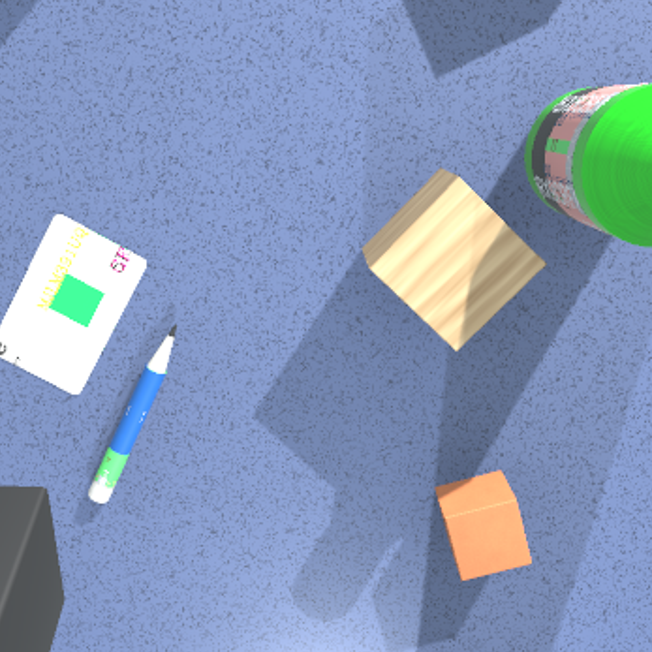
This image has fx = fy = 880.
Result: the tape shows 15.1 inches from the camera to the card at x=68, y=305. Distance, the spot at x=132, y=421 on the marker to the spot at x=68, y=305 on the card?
around 2.3 inches

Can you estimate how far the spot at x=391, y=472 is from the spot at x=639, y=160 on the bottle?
around 7.4 inches

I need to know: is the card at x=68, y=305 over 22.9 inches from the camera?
nope

